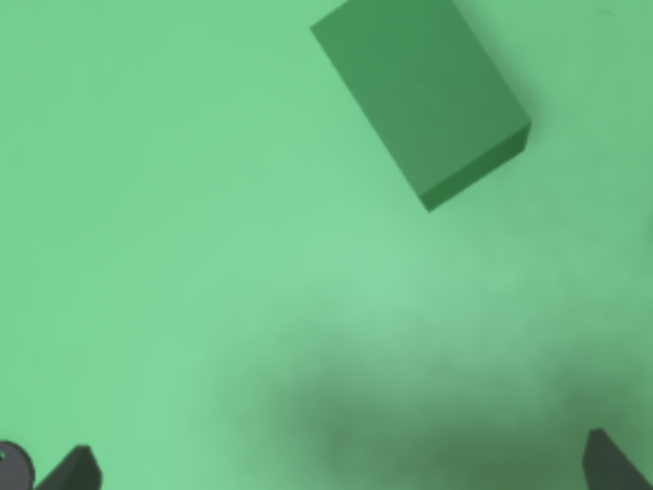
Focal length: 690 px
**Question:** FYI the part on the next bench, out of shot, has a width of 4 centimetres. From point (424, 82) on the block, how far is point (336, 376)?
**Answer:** About 11 centimetres apart.

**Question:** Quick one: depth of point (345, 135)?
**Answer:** Approximately 25 centimetres.

